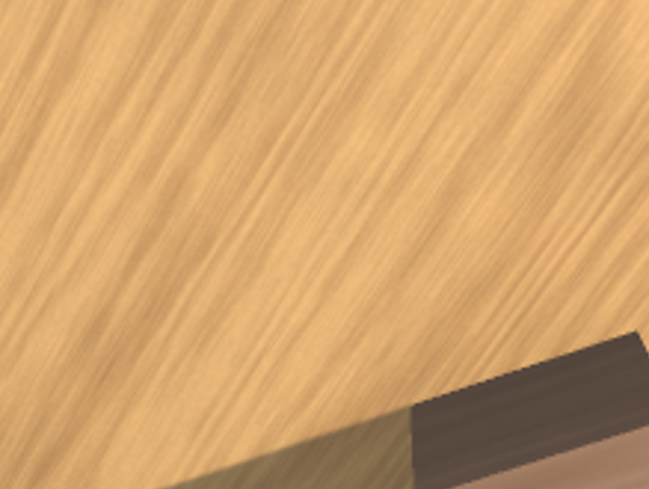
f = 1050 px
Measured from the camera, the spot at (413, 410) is 5.9 inches away.
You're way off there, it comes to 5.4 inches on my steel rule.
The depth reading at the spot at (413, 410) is 5.4 inches.
